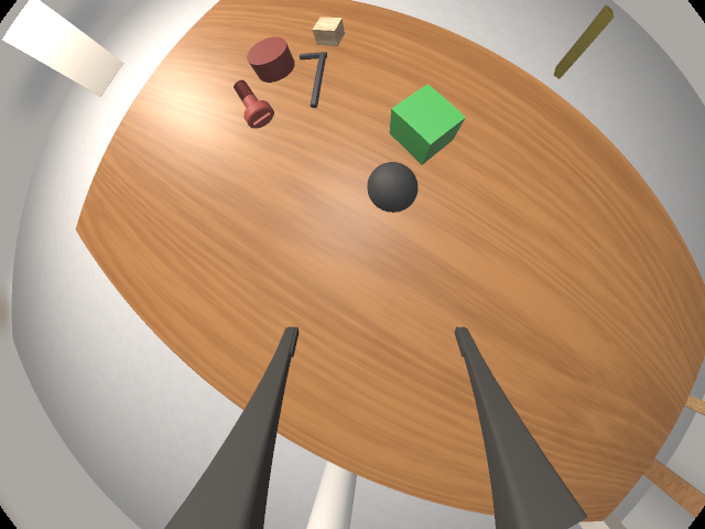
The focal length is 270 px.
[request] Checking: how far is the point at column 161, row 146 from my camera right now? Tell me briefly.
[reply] Roughly 265 mm from the viewpoint.
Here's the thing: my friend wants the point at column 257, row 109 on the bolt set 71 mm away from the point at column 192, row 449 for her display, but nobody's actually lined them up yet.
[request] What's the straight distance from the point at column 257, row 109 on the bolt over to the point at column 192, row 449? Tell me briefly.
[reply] I'd say 1926 mm.
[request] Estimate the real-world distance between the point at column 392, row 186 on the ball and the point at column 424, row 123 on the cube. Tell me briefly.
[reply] Just about 62 mm.
